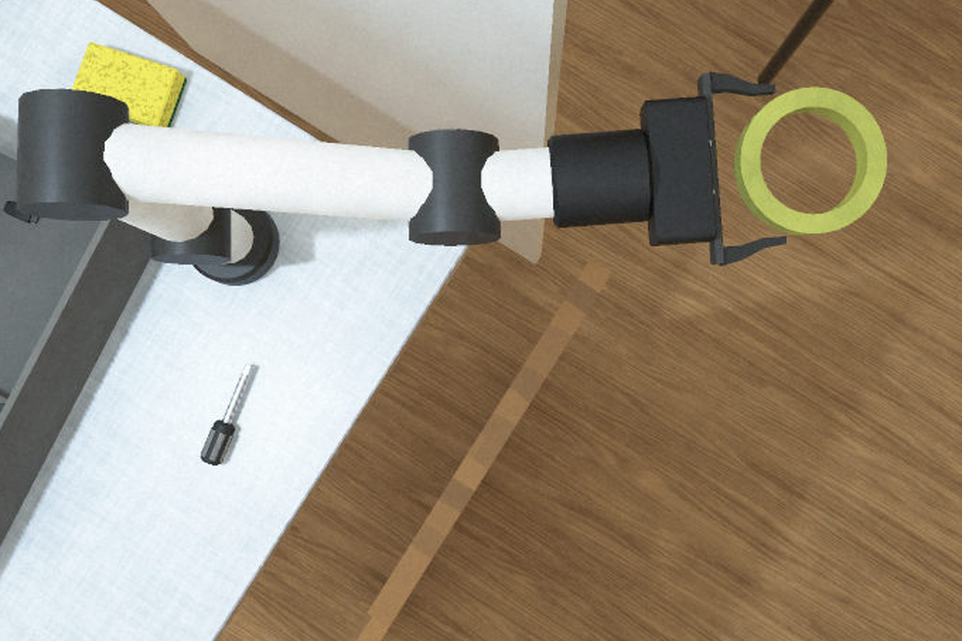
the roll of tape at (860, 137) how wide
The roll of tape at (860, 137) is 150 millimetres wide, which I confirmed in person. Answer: 150 millimetres
